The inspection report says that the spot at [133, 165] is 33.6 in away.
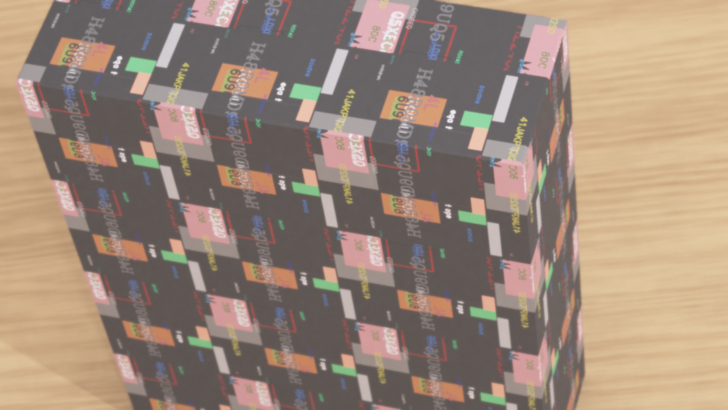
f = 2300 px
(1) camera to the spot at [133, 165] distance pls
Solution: 33.6 in.
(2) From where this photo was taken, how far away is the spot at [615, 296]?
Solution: 40.8 in.
